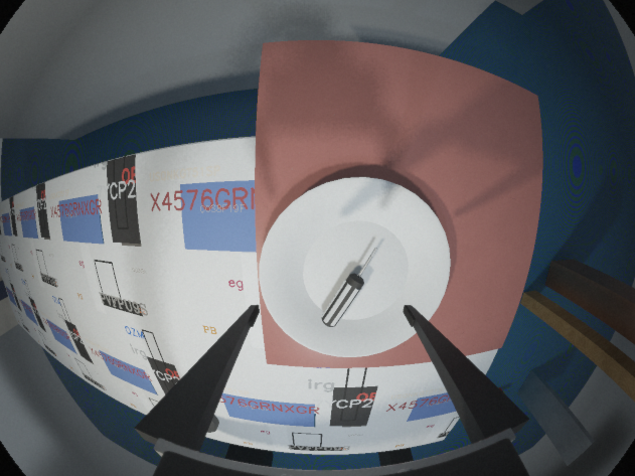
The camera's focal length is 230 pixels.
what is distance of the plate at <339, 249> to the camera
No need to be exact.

0.25 metres

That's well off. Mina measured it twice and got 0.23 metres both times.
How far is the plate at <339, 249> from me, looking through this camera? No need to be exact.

0.23 metres

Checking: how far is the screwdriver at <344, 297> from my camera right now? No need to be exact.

0.22 metres

